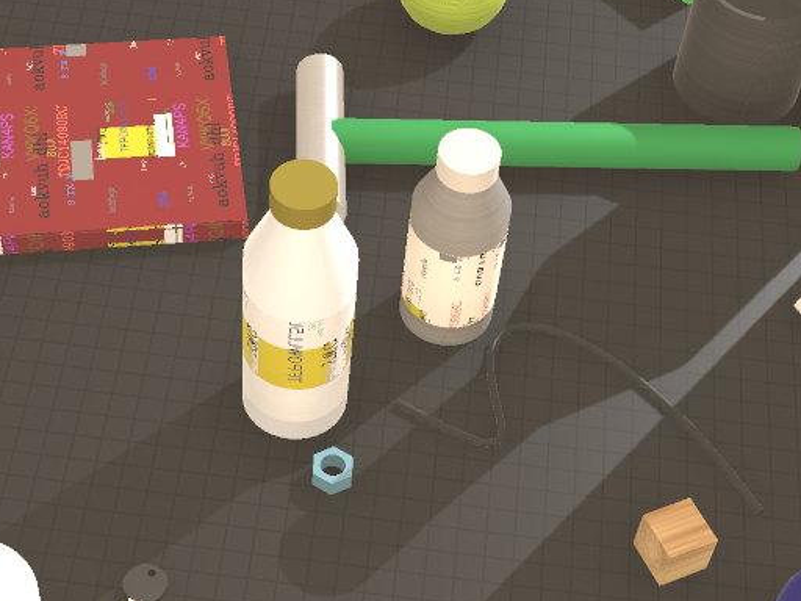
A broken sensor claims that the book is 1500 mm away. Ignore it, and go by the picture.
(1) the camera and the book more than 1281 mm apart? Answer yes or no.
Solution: No.
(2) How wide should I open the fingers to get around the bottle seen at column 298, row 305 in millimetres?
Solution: 51 mm.
